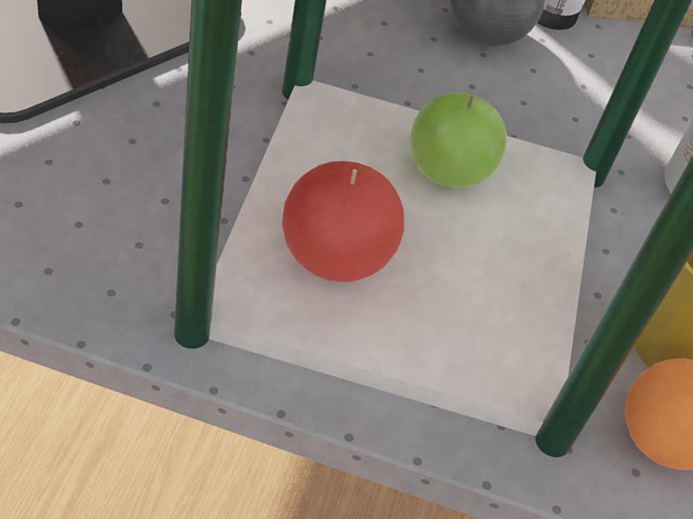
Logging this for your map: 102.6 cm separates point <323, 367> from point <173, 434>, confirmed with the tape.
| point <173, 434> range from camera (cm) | 176.1 |
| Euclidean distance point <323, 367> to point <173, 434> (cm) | 102.6 |
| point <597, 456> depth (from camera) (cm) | 78.7 |
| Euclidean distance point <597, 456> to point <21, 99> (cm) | 54.6 |
